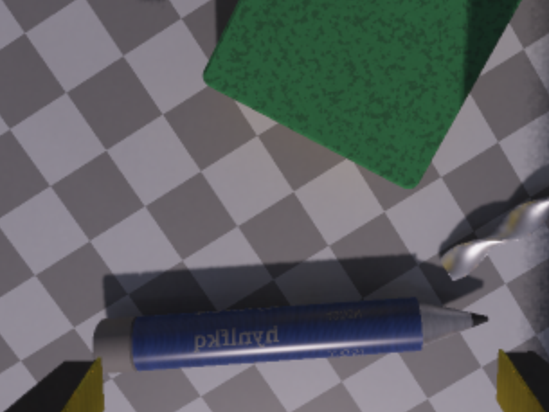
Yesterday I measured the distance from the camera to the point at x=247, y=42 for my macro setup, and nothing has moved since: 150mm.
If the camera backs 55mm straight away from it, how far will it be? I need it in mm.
205
